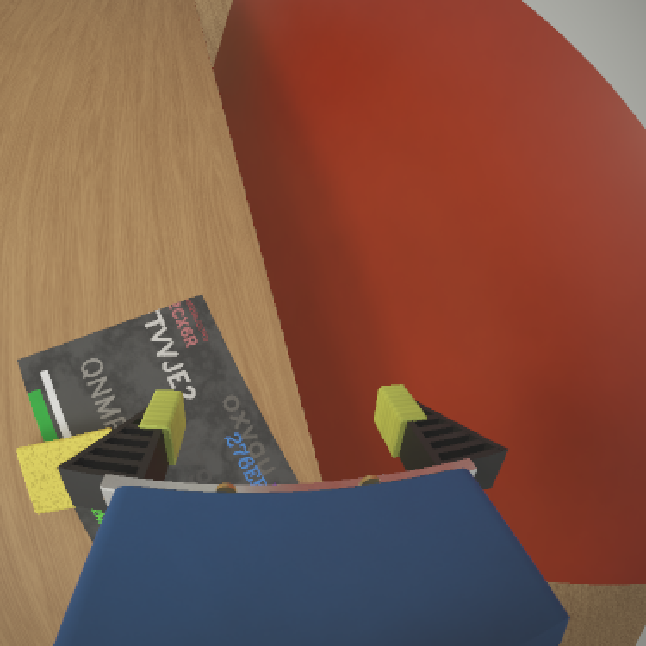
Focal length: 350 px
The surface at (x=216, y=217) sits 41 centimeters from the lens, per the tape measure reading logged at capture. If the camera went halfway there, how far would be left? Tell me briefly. That comes to 20.5 centimeters.
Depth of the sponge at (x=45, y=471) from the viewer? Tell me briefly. 21.7 centimeters.
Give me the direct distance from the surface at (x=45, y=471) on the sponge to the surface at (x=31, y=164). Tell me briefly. Straight line: 37.4 centimeters.
